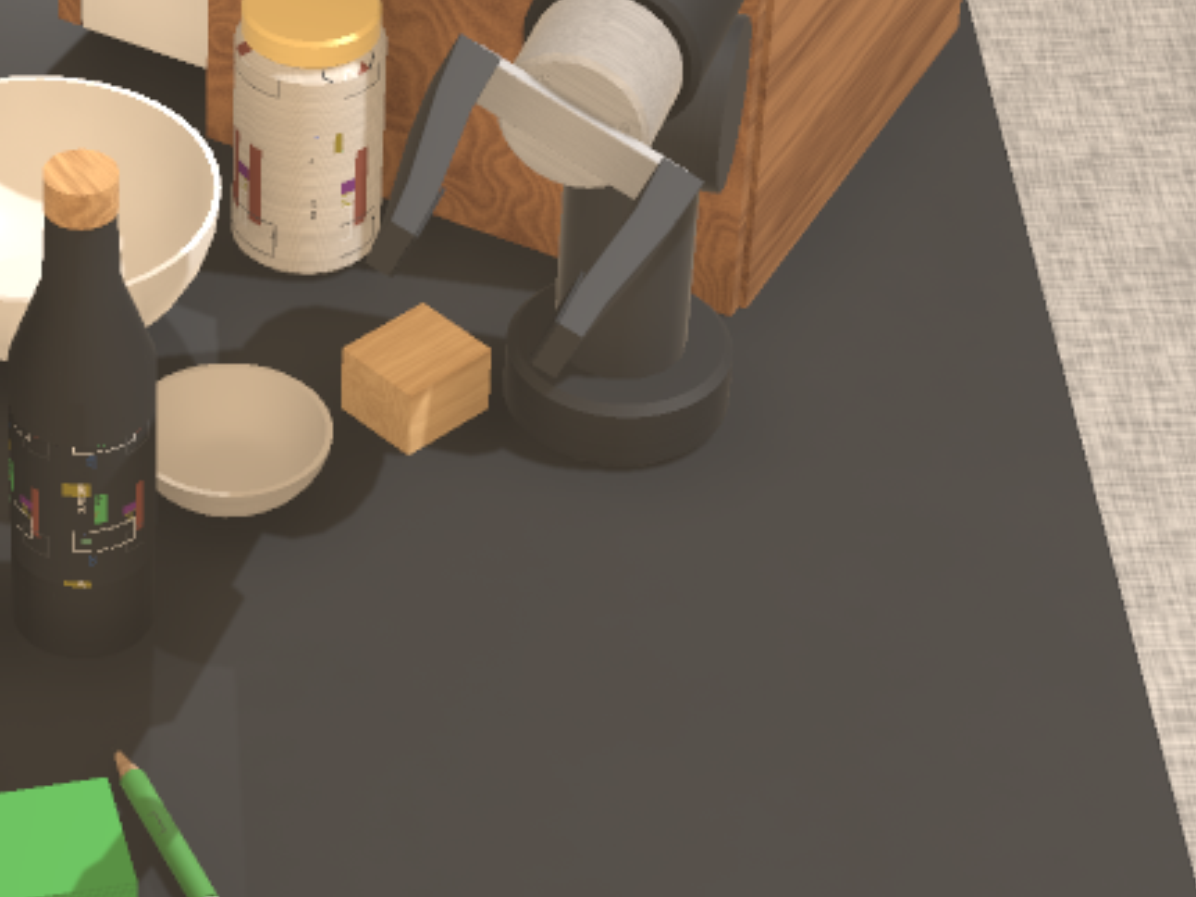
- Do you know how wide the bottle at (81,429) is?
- approx. 0.06 metres
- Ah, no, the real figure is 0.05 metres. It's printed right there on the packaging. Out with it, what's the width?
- 0.05 metres
